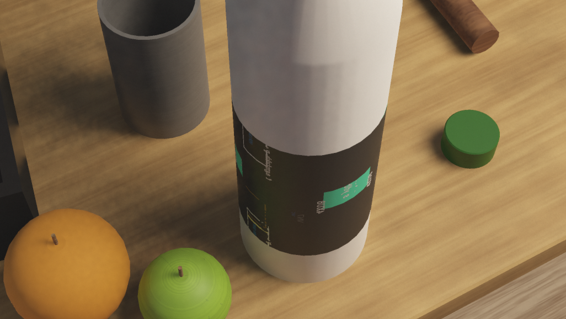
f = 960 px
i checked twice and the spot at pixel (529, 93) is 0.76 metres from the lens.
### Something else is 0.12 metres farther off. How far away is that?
It works out to 0.88 metres.

